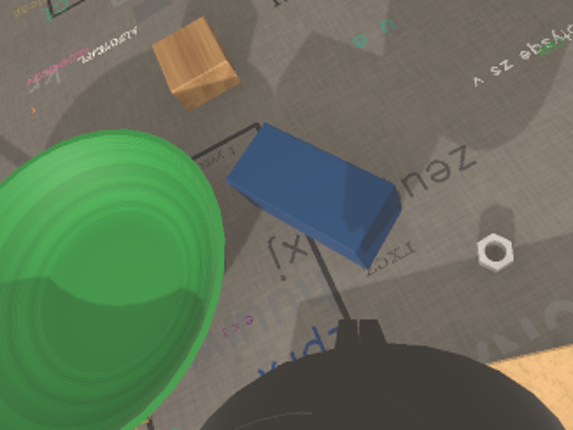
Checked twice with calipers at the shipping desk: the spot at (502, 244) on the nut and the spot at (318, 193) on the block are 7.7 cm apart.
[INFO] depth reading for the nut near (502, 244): 19.1 cm.
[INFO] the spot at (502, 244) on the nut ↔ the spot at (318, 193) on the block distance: 7.7 cm.
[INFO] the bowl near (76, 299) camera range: 24.7 cm.
